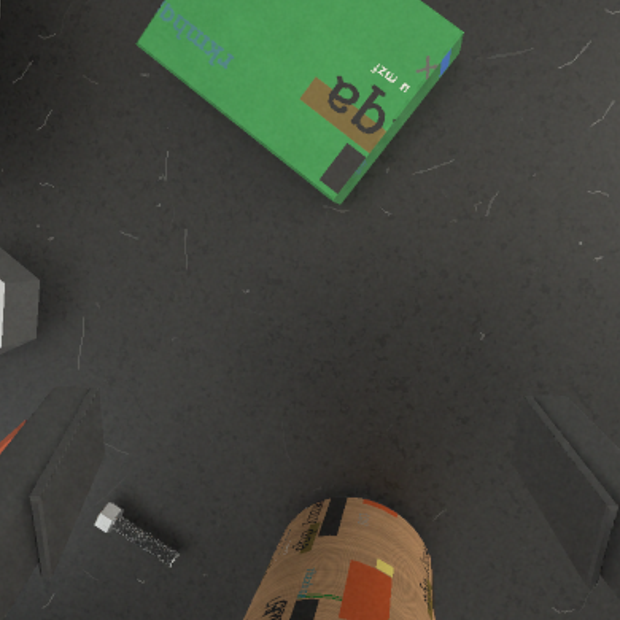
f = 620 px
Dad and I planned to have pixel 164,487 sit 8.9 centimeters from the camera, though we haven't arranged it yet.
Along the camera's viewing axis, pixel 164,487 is 22.5 centimeters out.
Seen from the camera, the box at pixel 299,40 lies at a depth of 17.9 centimeters.
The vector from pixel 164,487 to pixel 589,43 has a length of 20.1 centimeters.
